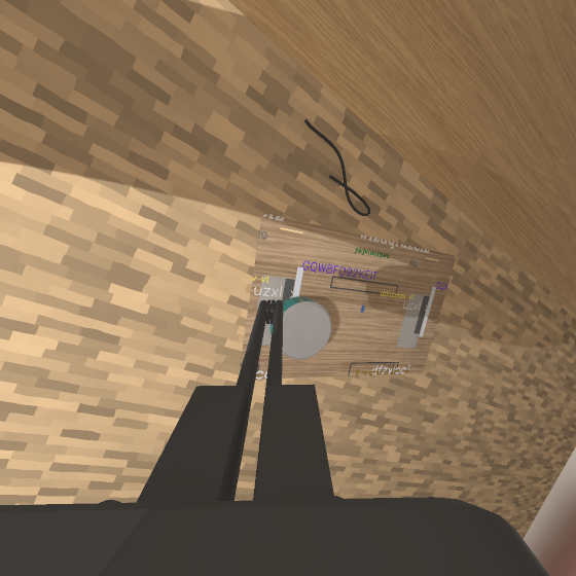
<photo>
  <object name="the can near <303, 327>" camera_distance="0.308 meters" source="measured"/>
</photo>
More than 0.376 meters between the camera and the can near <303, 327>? no
